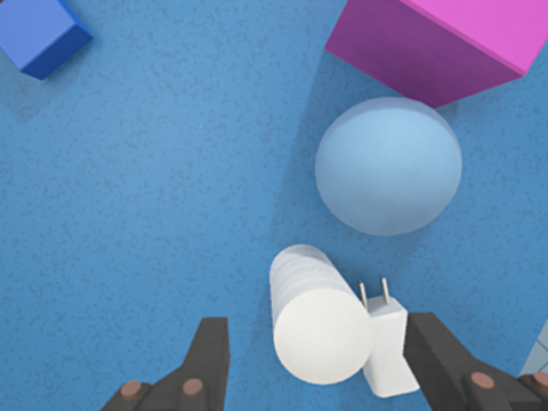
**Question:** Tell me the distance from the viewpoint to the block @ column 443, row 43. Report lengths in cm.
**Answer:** 13.3cm

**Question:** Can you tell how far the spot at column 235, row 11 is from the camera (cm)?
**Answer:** 19cm

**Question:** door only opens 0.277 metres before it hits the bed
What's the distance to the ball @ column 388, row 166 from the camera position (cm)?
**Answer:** 13.6cm

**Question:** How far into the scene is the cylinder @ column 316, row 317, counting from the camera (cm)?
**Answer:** 12.9cm

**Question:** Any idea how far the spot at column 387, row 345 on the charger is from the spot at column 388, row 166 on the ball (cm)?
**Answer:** 10.4cm

